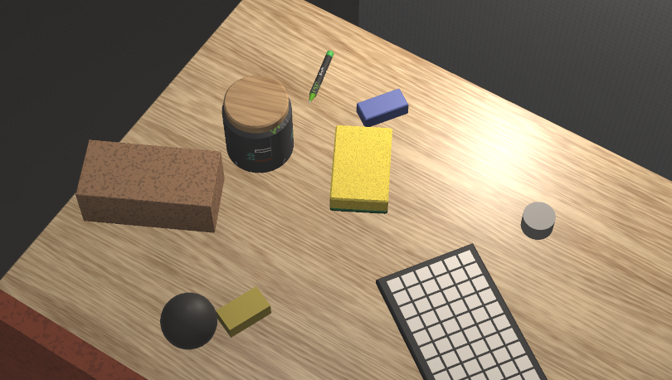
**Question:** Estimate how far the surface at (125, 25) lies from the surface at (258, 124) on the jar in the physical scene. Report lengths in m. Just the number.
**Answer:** 1.4

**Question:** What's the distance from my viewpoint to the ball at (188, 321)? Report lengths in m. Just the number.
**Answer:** 1.5

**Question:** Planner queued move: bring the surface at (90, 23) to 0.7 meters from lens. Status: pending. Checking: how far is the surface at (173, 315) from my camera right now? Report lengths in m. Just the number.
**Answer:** 1.5

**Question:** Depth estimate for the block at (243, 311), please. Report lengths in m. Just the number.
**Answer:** 1.6

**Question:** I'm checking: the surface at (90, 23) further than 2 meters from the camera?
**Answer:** yes

